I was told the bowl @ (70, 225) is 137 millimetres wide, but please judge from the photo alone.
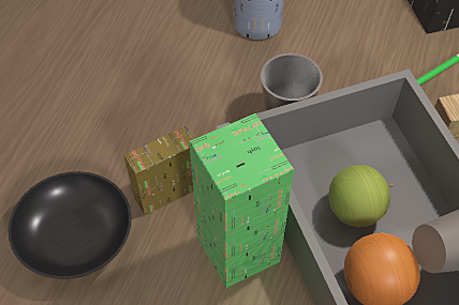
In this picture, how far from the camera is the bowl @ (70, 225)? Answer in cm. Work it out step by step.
Physical size ≈ 13.1 cm
Opposite edges: (9, 225), (130, 225)
Size in pixels = 130 − 9 = 121 px
Focal length ≈ 660 px
Distance = focal length × physical size ÷ size in pixels = 660 × 13.1 ÷ 121 = 71.5 cm
